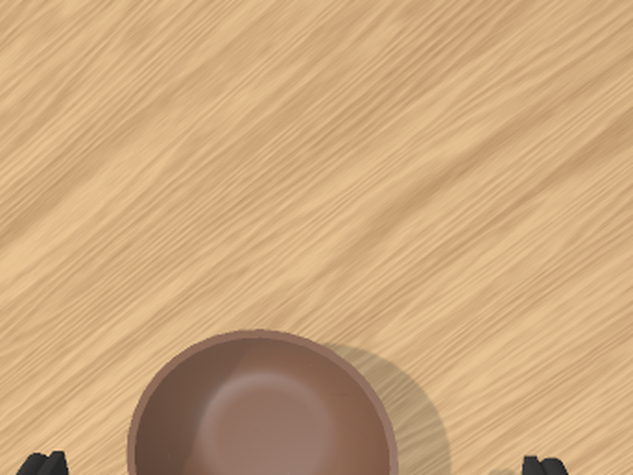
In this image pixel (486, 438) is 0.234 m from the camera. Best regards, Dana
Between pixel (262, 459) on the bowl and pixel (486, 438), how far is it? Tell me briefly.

Straight line: 0.087 m.

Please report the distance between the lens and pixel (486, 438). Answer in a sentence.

The camera is 0.234 m from pixel (486, 438).

